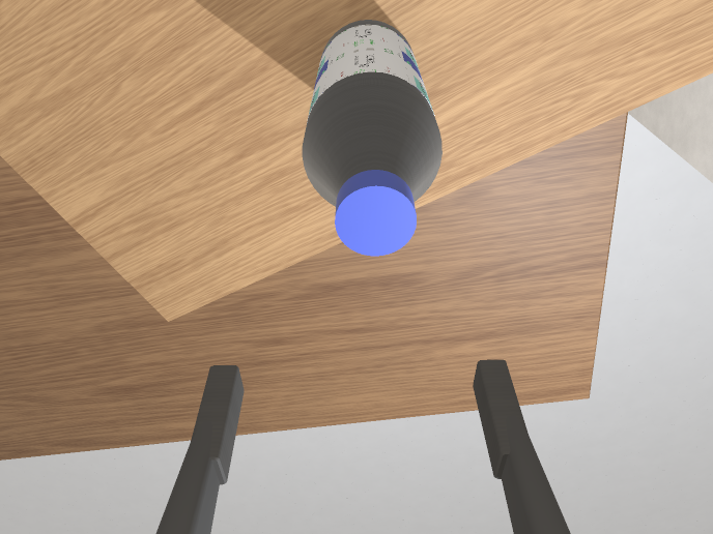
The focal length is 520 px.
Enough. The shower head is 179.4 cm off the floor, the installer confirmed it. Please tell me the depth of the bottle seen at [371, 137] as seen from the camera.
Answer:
I'd say 20.6 cm.
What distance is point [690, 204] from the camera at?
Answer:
I'd estimate 126.8 cm.
